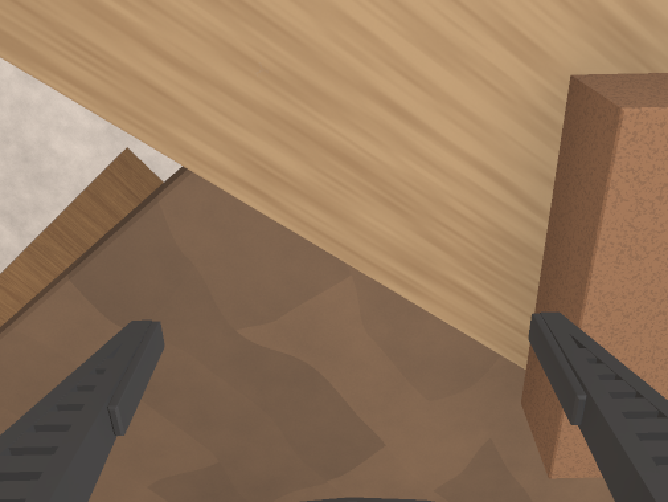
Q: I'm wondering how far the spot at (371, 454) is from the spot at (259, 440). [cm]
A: 6.1 centimeters.
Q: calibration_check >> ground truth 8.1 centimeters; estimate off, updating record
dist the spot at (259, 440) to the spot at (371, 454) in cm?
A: 8.1 centimeters.
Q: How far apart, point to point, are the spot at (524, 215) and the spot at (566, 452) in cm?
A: 13.7 centimeters.
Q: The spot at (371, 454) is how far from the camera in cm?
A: 43.2 centimeters.
